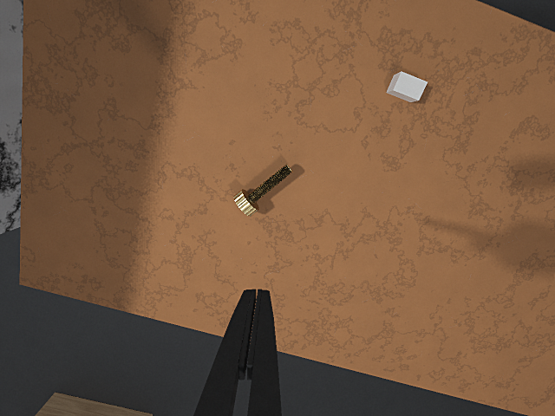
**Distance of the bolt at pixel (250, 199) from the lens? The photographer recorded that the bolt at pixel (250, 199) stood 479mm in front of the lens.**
479mm

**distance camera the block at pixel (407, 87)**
425mm

